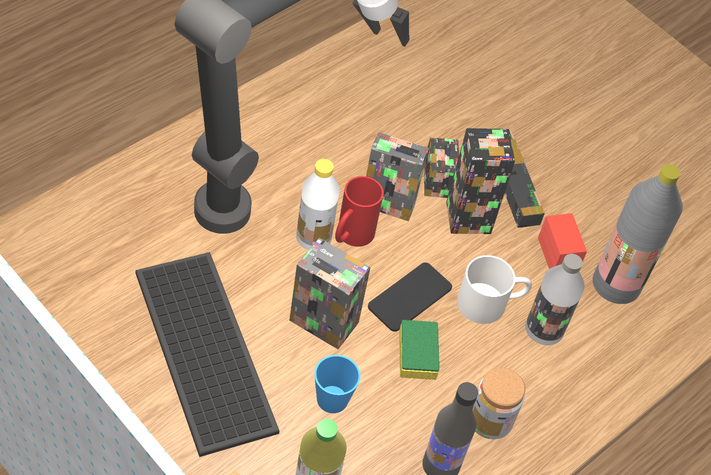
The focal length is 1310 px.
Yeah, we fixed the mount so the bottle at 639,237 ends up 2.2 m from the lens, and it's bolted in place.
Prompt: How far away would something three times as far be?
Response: 6.6 m.

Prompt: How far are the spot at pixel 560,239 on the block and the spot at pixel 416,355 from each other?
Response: 0.4 m.

